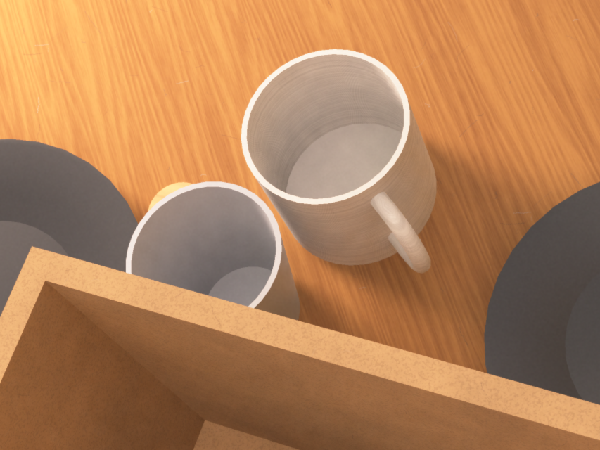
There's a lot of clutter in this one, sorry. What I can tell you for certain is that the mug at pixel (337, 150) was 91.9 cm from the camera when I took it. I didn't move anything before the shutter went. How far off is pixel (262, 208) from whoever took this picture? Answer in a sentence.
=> In camera coordinates, pixel (262, 208) has a depth of 81.1 cm.
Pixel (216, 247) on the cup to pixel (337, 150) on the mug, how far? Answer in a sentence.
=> The direct distance between pixel (216, 247) on the cup and pixel (337, 150) on the mug works out to 10.7 cm.
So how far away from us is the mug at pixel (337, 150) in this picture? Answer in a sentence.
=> Relative to the camera, the mug at pixel (337, 150) sits at a depth of 91.9 cm.
